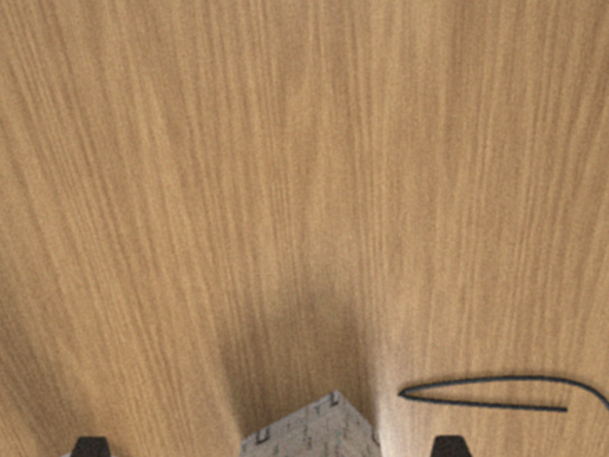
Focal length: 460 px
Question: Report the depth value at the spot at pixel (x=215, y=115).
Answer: approx. 9.8 in

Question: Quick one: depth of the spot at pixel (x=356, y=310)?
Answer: approx. 11.6 in

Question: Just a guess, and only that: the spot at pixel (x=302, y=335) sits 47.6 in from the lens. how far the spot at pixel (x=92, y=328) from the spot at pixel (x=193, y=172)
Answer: approx. 5.4 in

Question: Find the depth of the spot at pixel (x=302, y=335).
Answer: approx. 12 in

